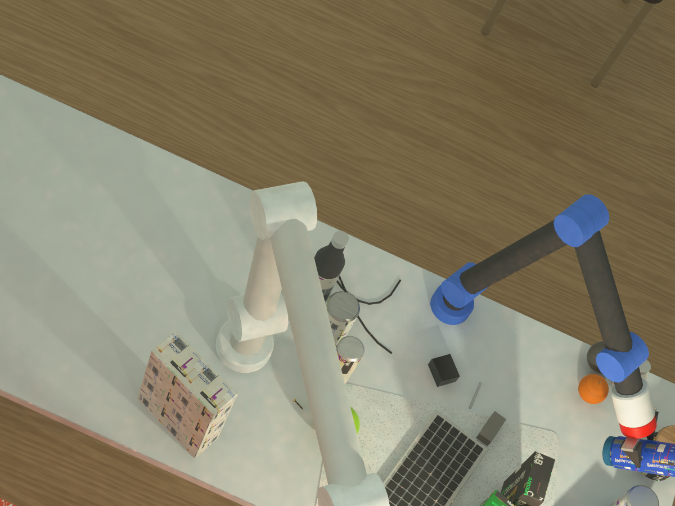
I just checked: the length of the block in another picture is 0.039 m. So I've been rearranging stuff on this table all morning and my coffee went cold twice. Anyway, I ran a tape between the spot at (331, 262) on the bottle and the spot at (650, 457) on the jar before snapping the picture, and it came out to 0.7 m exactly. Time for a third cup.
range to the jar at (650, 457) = 2.66 m
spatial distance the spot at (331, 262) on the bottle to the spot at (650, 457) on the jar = 0.7 m
